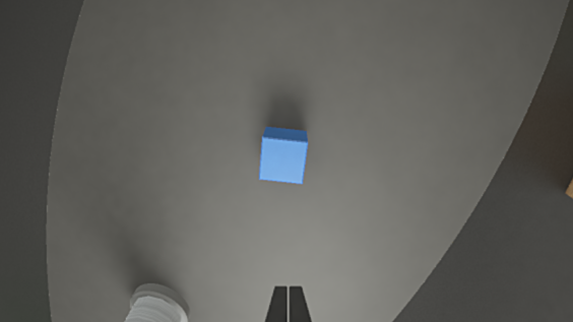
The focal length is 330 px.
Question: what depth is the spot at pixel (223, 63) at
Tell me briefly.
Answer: 31.8 cm from the camera.

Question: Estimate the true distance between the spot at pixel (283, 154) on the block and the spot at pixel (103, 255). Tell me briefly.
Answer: Looks like 31.1 cm.

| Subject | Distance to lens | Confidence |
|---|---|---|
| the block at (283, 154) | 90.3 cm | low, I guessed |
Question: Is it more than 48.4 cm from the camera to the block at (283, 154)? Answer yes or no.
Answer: no

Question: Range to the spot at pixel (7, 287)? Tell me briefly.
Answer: Estimated at 136.8 cm.

